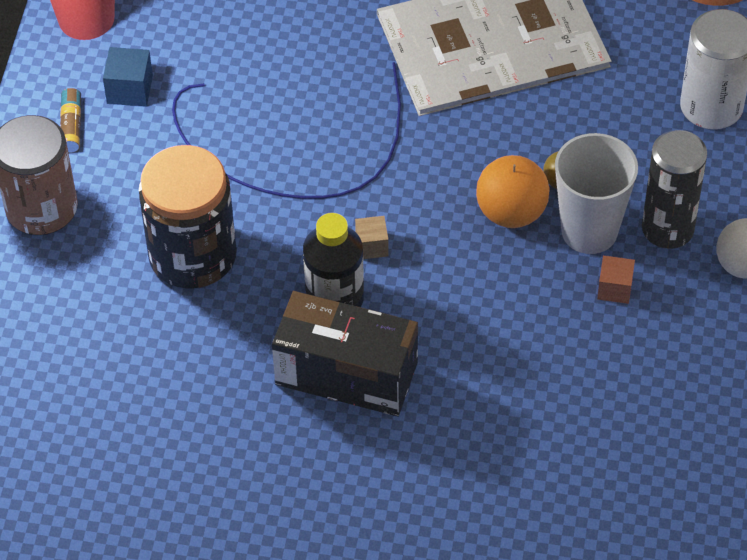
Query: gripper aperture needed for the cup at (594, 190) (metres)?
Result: about 0.07 m
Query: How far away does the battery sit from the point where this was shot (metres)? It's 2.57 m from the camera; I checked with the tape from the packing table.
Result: 2.57 m
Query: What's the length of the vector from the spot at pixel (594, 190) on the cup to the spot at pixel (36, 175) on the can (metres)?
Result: about 0.57 m
